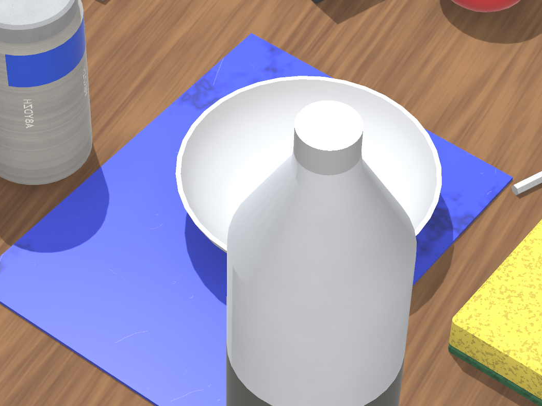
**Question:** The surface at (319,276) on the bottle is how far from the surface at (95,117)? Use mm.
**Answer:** Around 436 mm.

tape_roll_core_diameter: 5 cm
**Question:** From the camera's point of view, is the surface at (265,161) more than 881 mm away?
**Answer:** Yes.

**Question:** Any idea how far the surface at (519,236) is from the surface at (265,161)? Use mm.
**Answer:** Around 166 mm.

